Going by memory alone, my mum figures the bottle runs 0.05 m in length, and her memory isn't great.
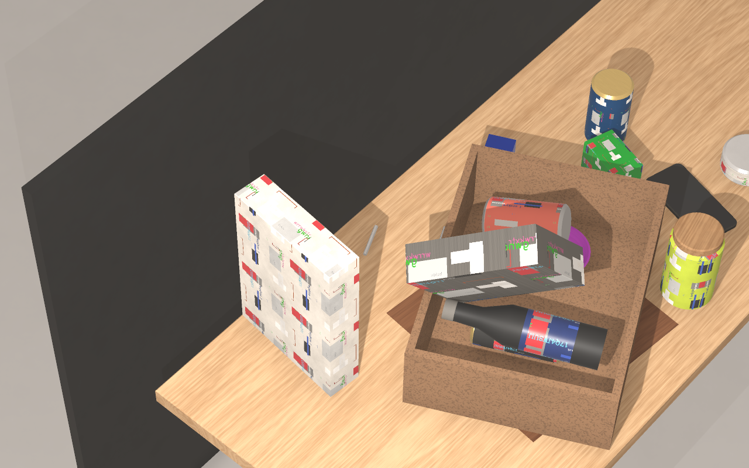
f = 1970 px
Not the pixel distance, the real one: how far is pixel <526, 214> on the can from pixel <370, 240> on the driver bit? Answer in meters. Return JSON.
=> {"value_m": 0.24}
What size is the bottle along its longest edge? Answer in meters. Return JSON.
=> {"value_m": 0.23}
